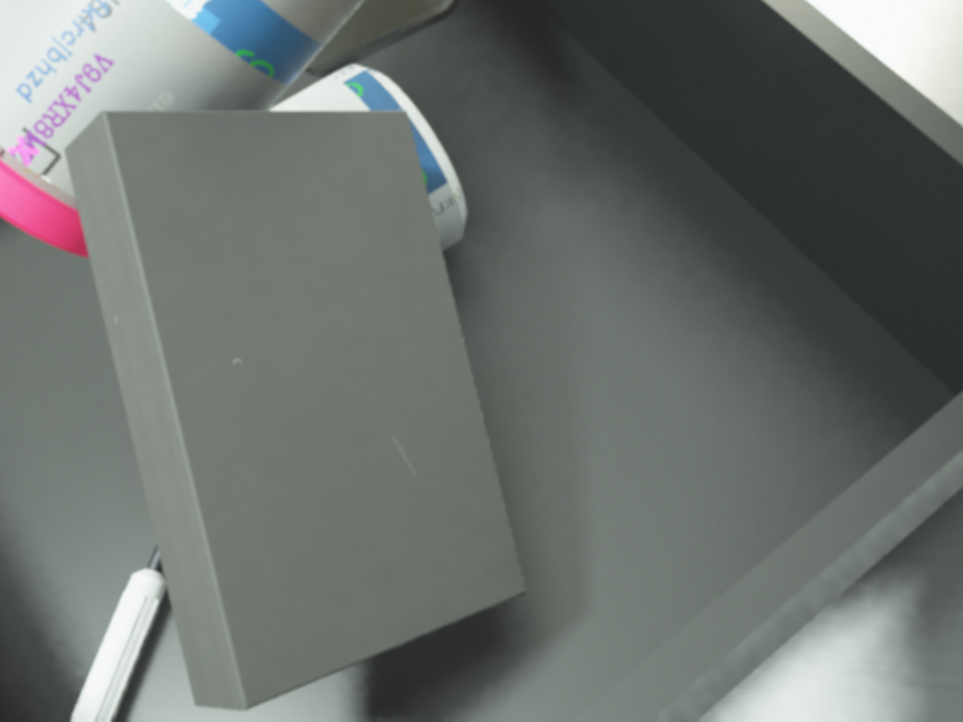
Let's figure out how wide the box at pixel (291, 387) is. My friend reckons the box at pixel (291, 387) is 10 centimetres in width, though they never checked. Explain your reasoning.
Distance ≈ 34.9 cm
Edges: (128, 421), (462, 342)
Span in the image = √((462 − 128)² + (421 − 342)²) = 343 px
Focal length ≈ 1080 px
Actual span = distance × span in the image ÷ focal length = 34.9 × 343 ÷ 1080 = 11.1 cm
